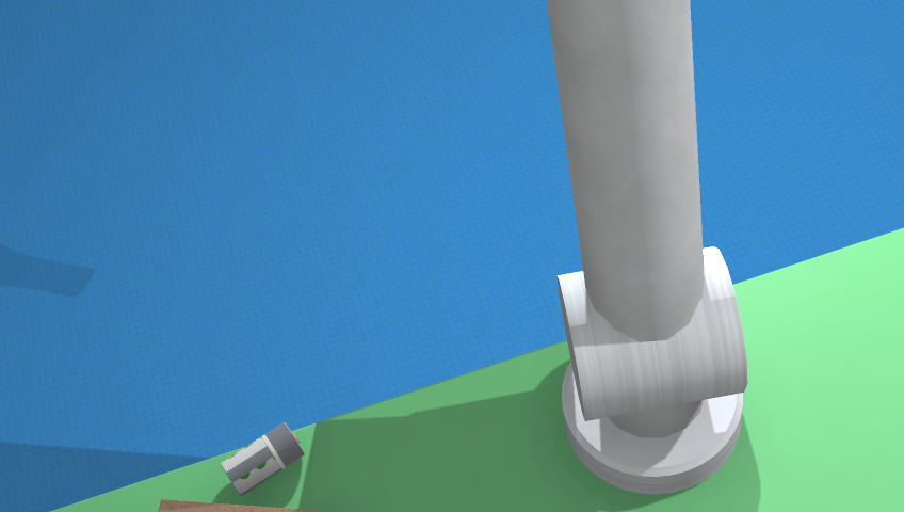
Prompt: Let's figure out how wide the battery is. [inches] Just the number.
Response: 1

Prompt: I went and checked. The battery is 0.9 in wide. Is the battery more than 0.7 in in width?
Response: Yes

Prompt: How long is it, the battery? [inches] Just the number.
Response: 1.8

